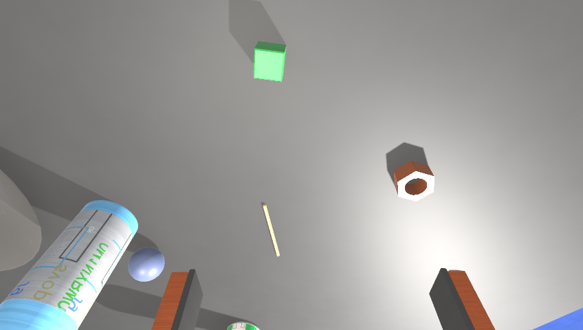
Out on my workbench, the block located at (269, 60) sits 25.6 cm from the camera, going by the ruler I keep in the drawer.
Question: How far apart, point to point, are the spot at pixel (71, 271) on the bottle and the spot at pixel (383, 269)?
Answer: Straight line: 38.6 cm.

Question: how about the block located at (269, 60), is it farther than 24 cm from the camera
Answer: Yes

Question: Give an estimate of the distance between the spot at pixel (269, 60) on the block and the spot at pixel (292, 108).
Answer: I get 6.2 cm.

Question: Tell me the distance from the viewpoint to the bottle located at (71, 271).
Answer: That's 31.6 cm.

